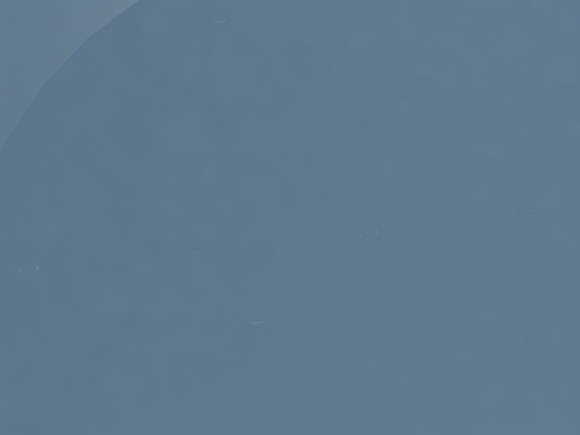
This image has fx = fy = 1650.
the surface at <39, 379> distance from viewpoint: 284 mm
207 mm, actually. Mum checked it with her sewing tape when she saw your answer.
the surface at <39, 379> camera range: 207 mm
